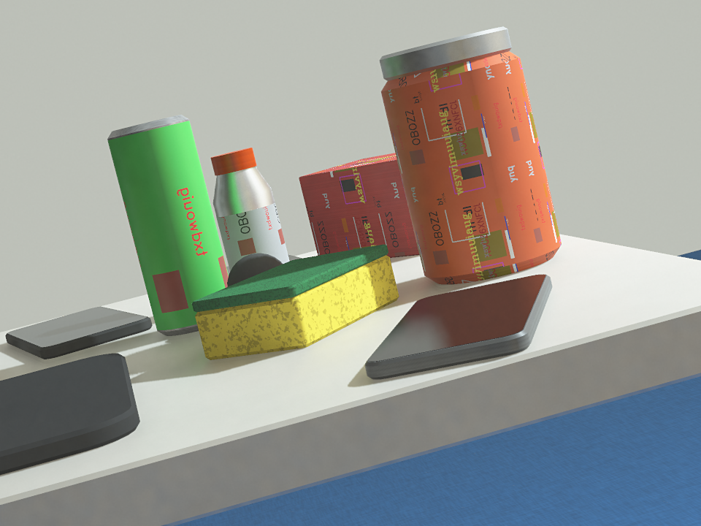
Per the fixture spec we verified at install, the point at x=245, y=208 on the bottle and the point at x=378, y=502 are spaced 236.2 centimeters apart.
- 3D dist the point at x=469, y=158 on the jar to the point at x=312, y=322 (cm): 13.4
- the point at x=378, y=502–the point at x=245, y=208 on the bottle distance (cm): 236.2
